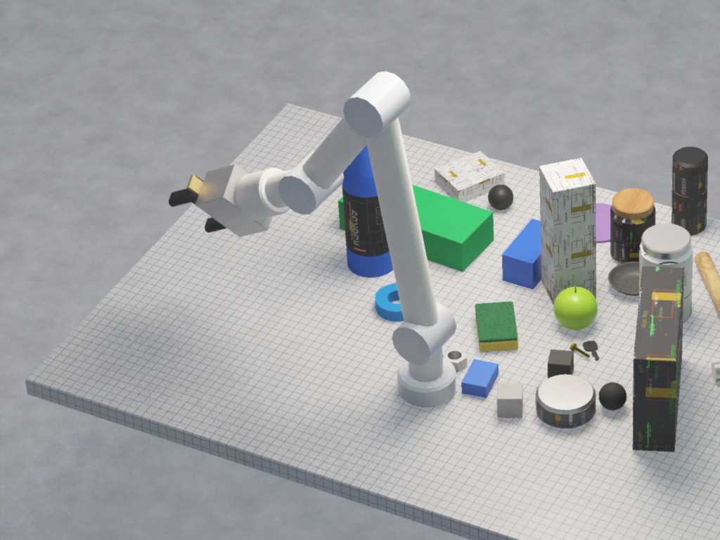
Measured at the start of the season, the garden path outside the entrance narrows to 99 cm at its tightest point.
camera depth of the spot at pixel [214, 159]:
625 cm
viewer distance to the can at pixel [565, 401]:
424 cm
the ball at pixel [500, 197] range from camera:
463 cm
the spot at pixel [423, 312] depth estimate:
421 cm
